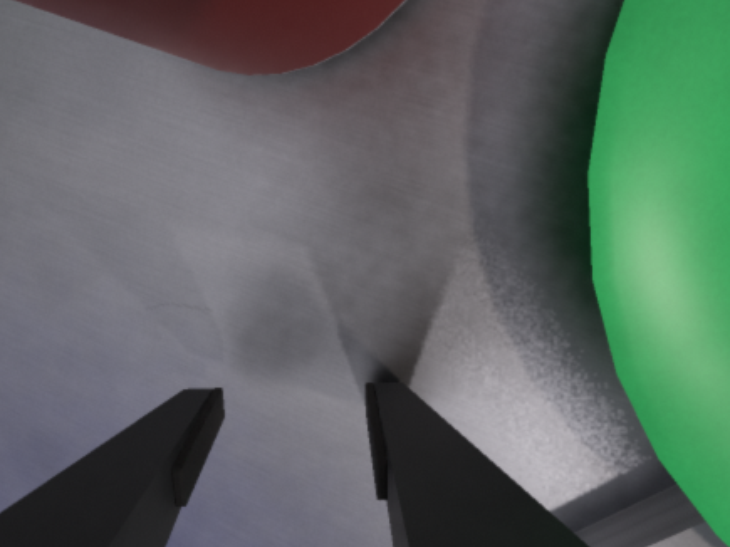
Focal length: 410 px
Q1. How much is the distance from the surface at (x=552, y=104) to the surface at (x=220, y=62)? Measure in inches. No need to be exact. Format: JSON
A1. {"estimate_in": 2}

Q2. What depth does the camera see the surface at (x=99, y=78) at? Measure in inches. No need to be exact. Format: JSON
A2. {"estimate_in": 3}

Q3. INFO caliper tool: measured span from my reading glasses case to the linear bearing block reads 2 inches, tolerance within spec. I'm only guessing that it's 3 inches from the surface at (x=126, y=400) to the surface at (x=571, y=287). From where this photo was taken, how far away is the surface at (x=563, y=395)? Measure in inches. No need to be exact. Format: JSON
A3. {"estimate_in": 3}

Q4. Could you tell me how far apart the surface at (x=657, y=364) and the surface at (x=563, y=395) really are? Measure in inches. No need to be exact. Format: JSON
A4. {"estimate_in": 1}

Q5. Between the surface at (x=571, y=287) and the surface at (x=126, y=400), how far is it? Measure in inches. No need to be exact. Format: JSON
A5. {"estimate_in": 4}

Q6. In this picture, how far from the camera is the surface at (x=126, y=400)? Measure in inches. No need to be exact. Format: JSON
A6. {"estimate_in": 4}

